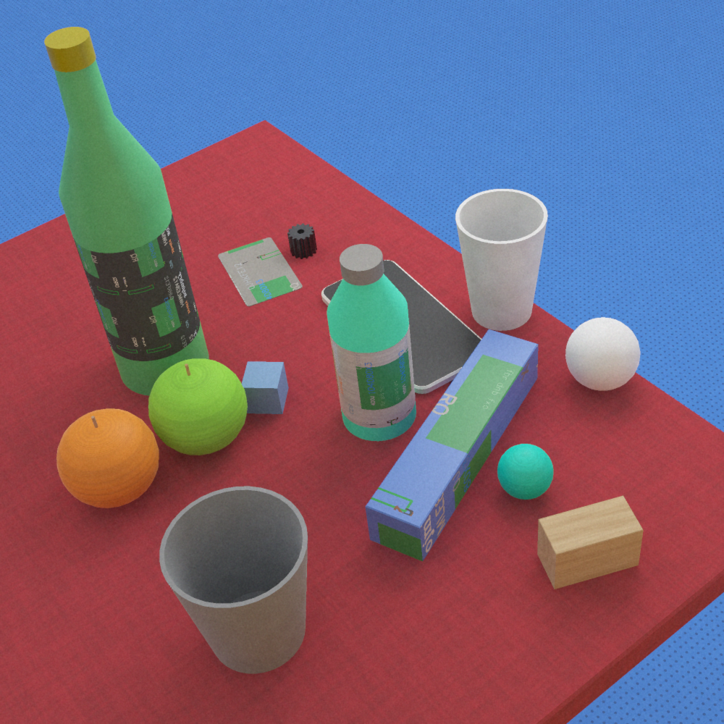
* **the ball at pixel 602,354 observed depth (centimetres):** 82.6
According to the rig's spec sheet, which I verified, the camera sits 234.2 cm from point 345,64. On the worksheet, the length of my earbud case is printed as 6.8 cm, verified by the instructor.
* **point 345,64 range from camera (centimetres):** 234.2
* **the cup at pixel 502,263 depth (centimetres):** 79.3
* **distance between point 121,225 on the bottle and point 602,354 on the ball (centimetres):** 33.7
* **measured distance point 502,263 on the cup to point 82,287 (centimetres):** 36.8
